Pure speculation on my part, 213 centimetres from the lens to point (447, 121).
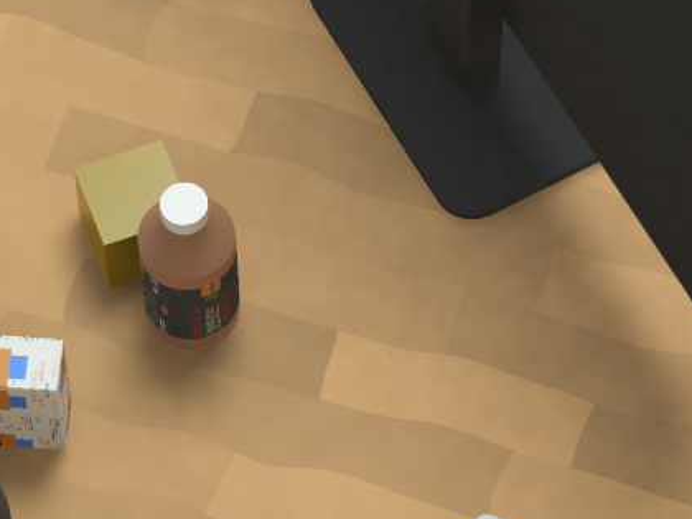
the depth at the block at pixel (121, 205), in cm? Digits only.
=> 286
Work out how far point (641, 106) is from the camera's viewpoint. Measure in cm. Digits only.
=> 271
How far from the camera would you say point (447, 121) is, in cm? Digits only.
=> 294
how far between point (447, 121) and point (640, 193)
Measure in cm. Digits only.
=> 20
